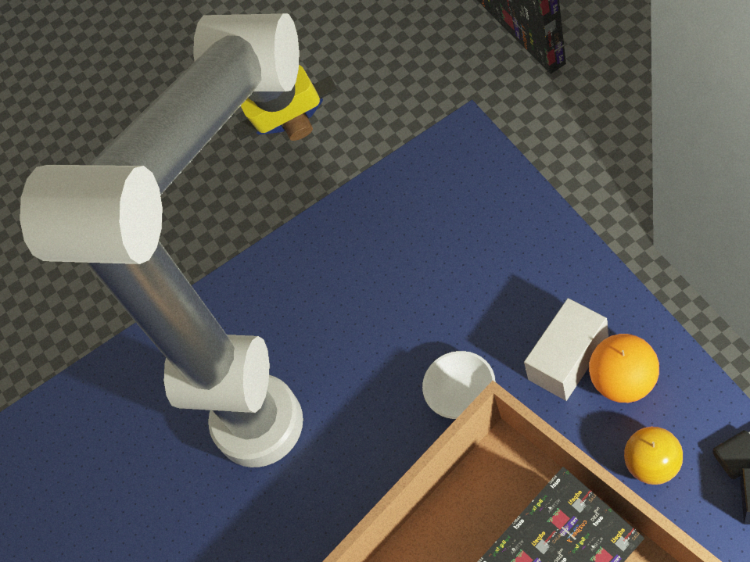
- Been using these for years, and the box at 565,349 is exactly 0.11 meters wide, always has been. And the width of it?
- The physical width of the box at 565,349 comes out to 0.11 meters.
